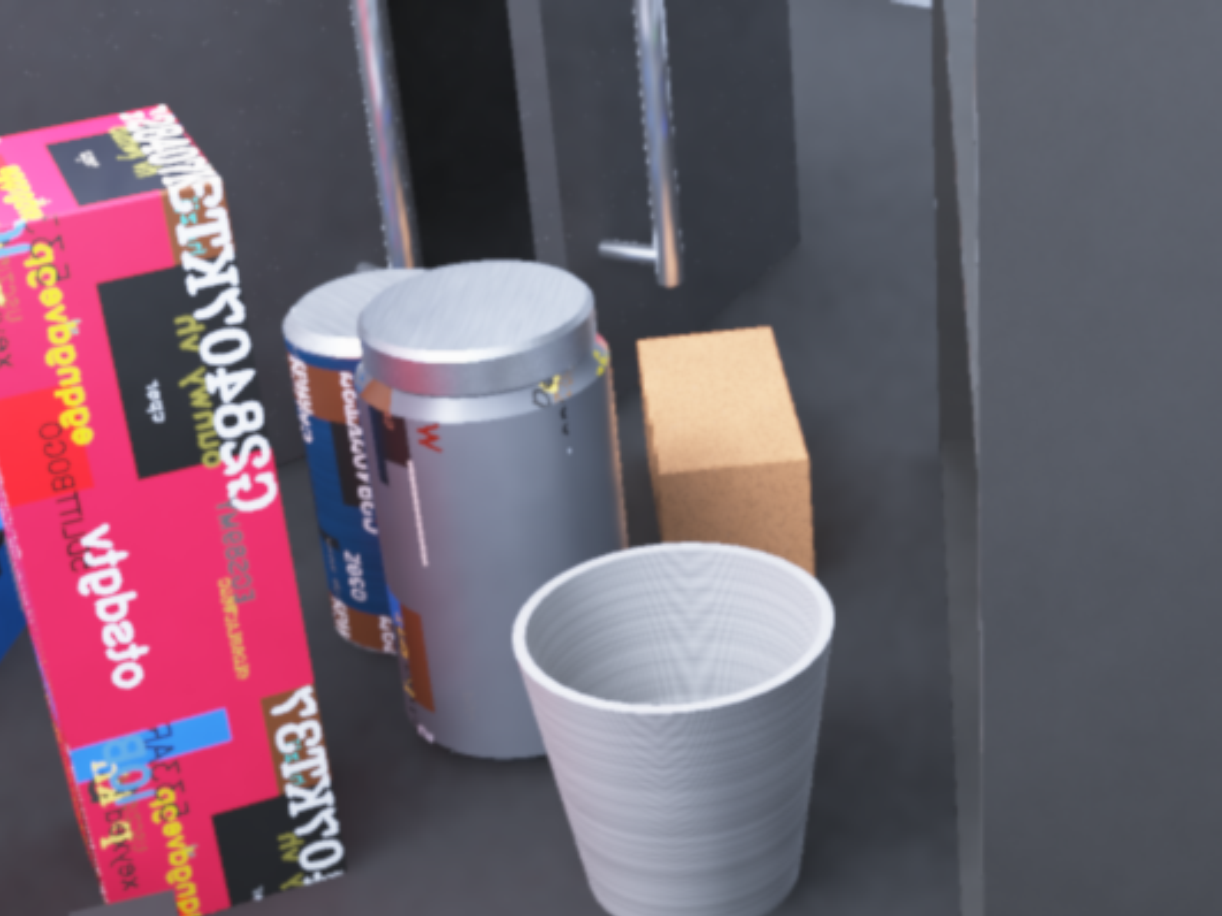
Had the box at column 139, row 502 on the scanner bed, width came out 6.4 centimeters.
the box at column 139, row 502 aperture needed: 6.4 centimeters
